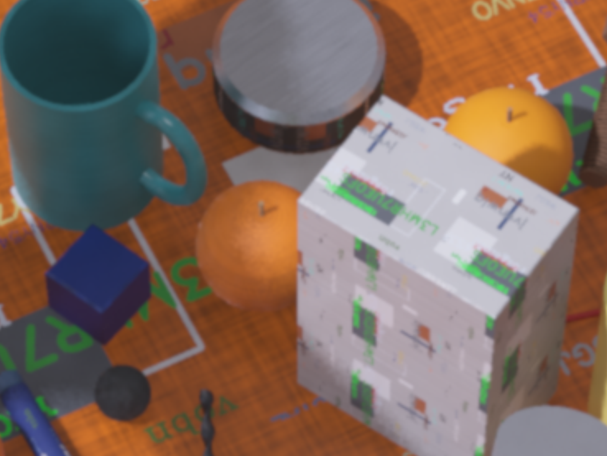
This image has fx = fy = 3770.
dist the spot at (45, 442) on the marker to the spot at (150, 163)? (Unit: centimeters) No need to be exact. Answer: 15
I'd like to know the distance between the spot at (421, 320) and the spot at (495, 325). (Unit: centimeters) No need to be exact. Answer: 5
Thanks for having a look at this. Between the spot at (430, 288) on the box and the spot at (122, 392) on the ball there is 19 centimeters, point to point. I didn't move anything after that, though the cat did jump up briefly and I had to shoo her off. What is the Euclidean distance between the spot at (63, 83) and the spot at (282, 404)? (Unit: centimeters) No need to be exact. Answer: 19
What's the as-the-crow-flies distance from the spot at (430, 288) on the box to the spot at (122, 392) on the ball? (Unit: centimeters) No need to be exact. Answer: 19
